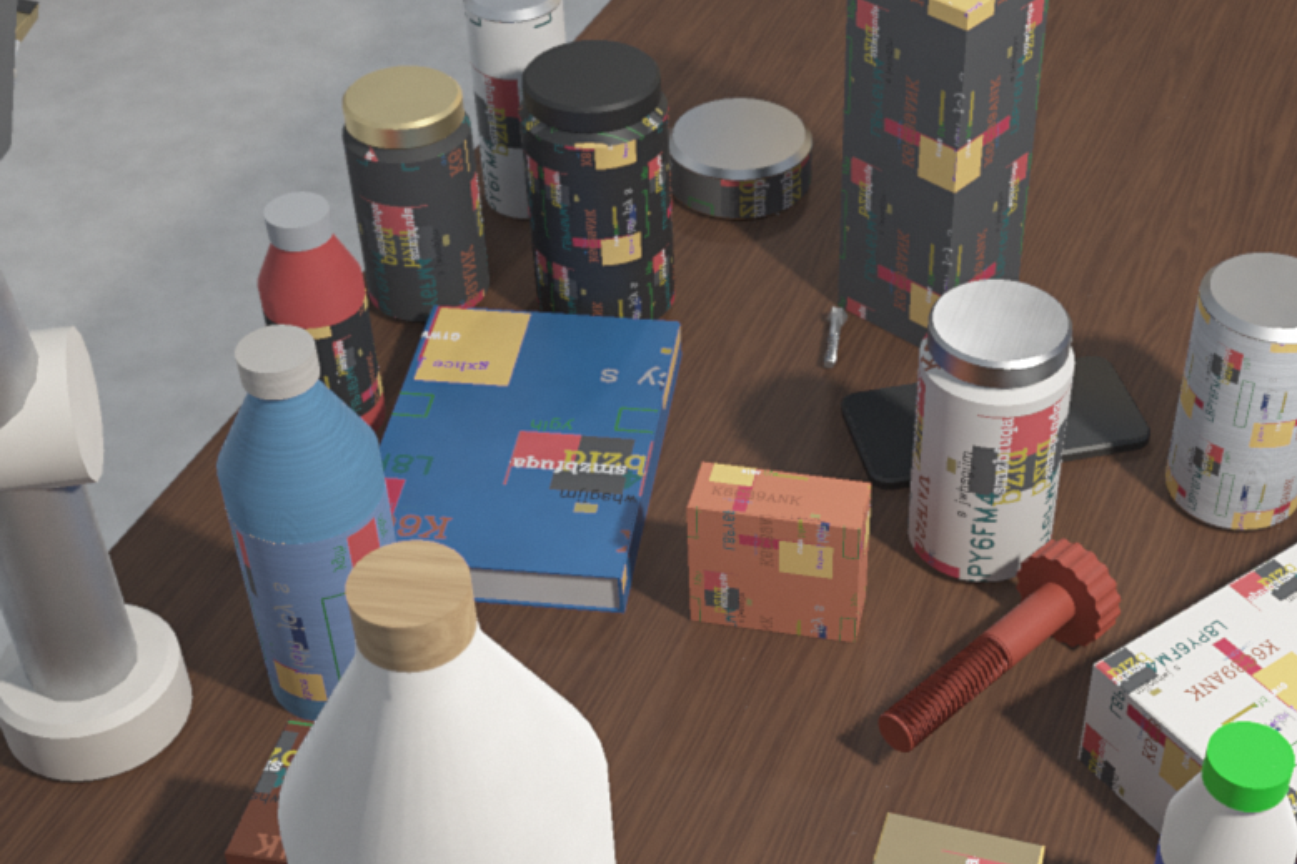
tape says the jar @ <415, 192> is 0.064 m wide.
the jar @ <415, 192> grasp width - 0.064 m
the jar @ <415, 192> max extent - 0.125 m
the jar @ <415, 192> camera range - 1 m
